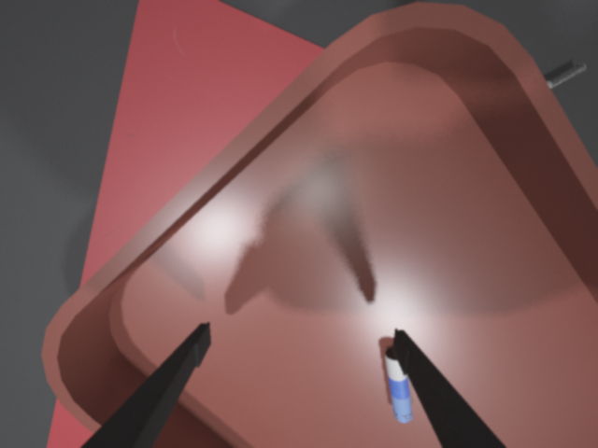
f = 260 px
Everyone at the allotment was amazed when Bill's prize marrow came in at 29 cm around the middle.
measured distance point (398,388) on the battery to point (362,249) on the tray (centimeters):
8.1
